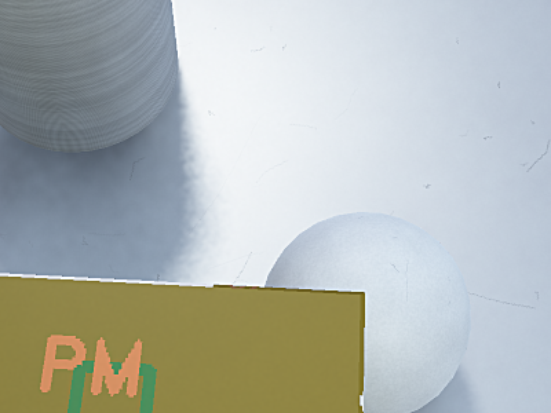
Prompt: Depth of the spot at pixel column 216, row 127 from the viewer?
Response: Close to 0.409 m.

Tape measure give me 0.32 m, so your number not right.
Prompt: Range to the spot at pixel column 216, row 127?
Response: Using the given value, 0.32 m.

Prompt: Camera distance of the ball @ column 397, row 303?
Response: That's 0.24 m.

